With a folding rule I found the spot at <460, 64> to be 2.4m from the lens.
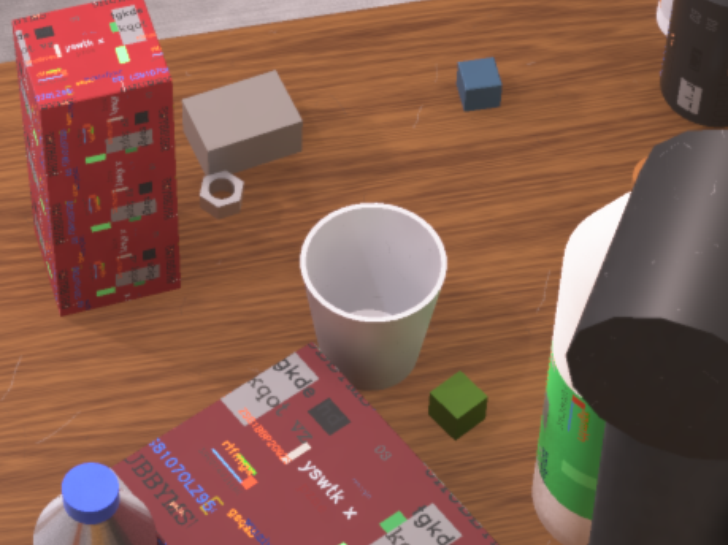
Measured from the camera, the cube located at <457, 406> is 2.2m away.
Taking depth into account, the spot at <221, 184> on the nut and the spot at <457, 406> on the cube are 0.3m apart.
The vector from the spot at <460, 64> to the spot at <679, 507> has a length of 0.8m.
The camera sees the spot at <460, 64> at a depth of 2.4m.
